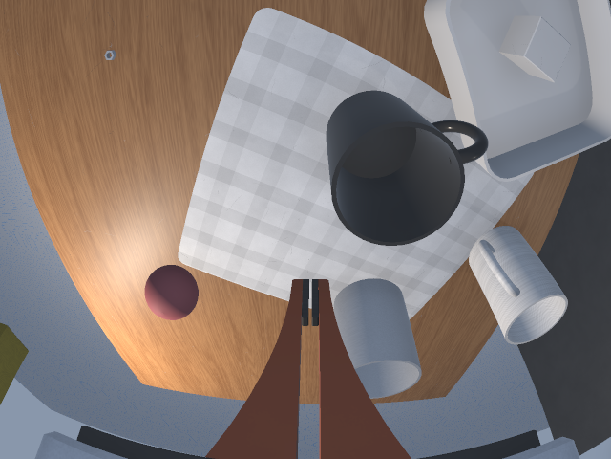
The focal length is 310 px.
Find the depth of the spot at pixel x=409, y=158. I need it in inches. ~10.7 inches.
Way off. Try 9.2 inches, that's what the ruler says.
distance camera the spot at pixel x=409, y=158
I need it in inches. 9.2 inches.
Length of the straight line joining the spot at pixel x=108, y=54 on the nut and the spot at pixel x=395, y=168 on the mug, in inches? ~10 inches.
